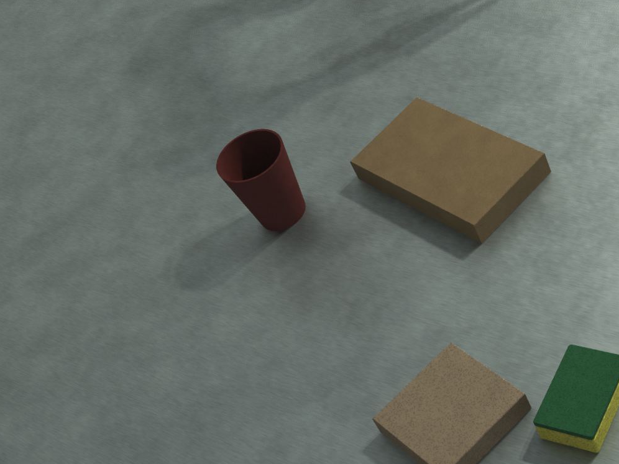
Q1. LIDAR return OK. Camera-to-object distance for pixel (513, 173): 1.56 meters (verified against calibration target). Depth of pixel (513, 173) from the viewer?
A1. 1.56 meters.

